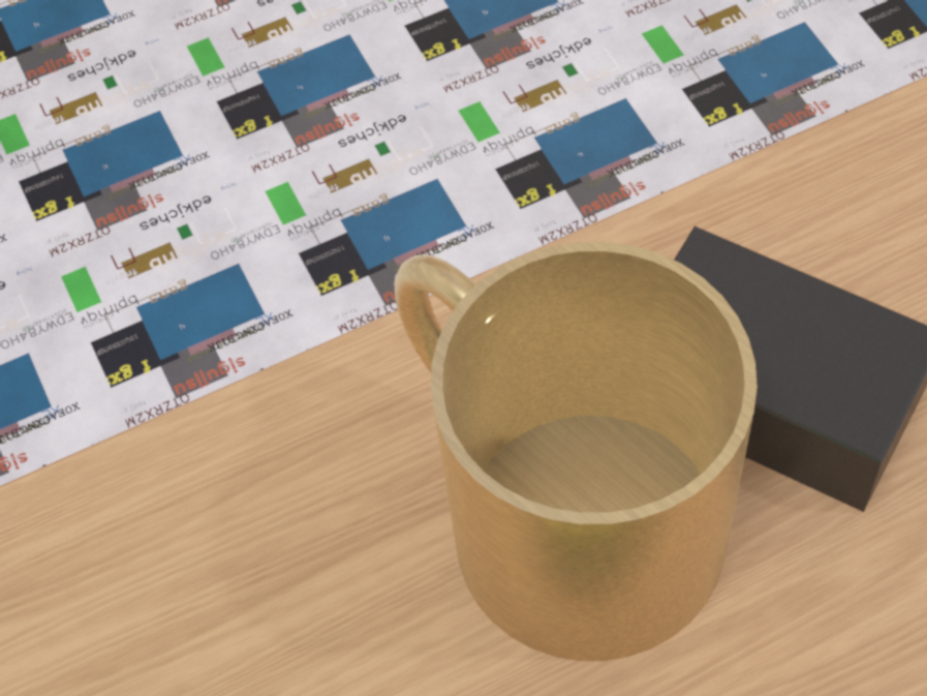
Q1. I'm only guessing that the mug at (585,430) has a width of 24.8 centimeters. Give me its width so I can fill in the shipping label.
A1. 8 centimeters.

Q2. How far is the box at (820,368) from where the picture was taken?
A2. 47.7 centimeters.

